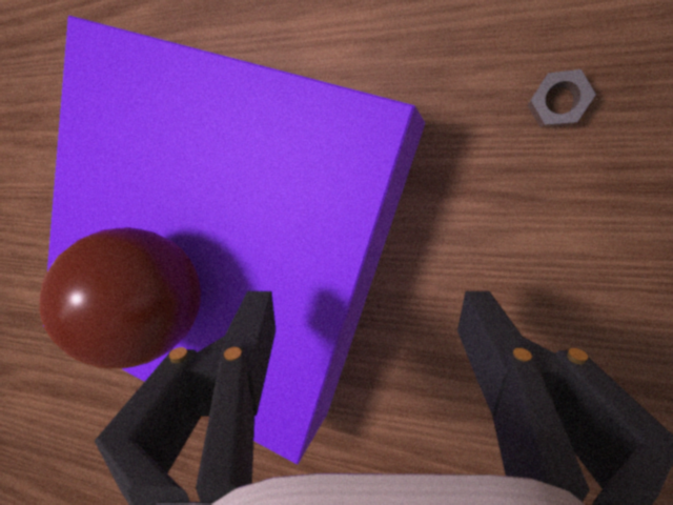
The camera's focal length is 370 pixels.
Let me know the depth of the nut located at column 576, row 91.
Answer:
0.147 m.
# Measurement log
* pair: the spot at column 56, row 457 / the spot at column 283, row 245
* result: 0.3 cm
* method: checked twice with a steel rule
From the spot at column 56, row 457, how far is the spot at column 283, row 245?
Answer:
It looks closer to 0.305 m, so I'd double-check that 0.3 cm.
